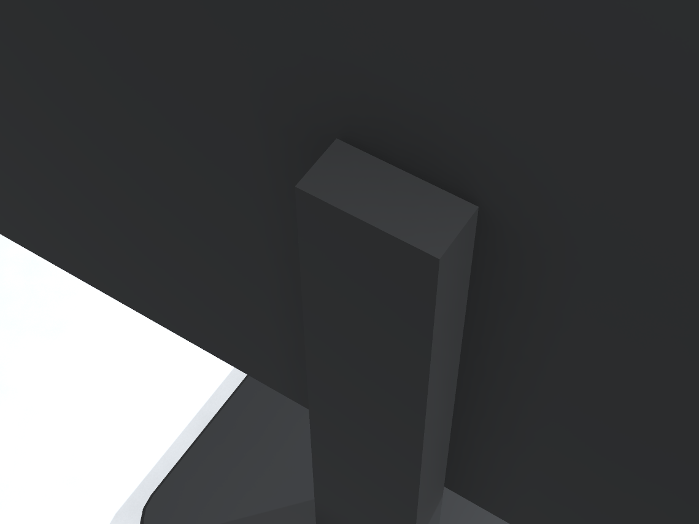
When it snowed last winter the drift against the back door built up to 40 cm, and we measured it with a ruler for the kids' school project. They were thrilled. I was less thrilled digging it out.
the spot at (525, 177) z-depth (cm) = 39
